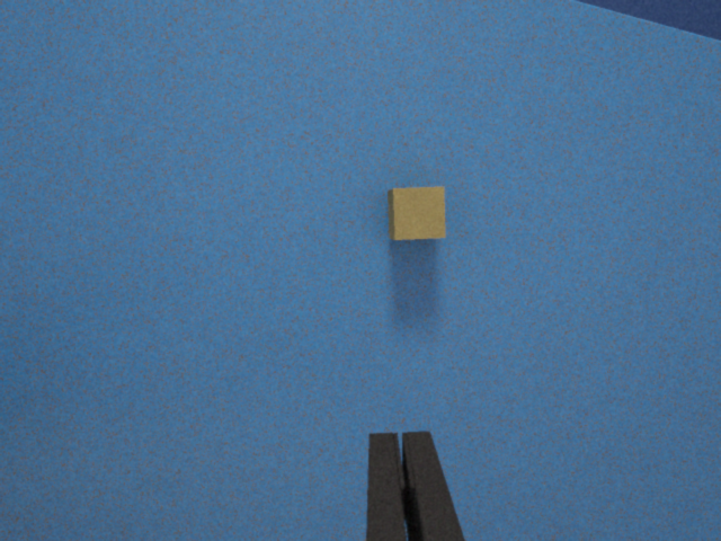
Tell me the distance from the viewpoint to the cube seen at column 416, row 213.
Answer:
approximately 32.8cm
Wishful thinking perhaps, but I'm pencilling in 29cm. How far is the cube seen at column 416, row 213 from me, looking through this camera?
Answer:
approximately 32.8cm
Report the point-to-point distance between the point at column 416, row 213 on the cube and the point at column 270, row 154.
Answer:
approximately 10.5cm
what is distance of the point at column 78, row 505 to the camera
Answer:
approximately 36.4cm
